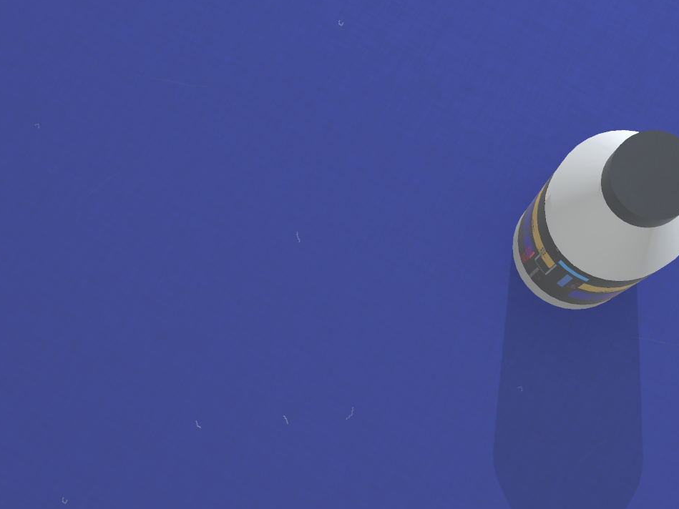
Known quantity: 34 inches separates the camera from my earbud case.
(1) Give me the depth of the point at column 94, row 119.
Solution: About 20.9 inches.
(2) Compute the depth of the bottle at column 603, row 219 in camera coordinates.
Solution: 16.2 inches, roughly.
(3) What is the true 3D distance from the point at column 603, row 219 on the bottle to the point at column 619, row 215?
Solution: 0.4 inches
